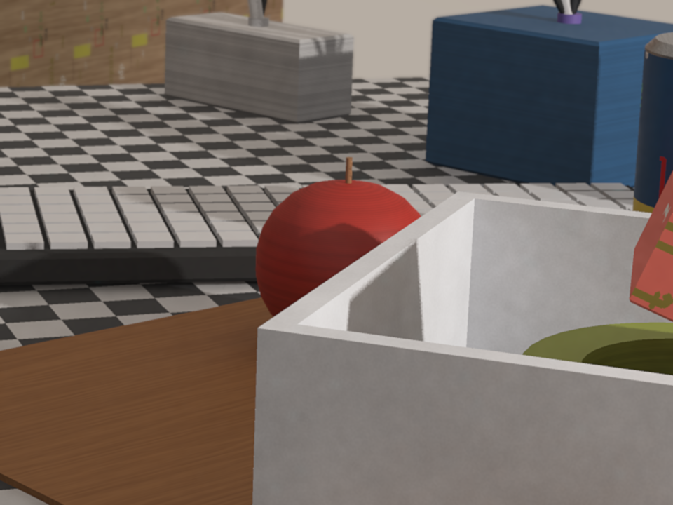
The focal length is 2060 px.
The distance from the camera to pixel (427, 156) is 119 cm.
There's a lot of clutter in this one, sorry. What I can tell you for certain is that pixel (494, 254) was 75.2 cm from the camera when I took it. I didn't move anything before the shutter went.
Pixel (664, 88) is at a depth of 82.1 cm.
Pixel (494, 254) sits 75.2 cm from the camera.
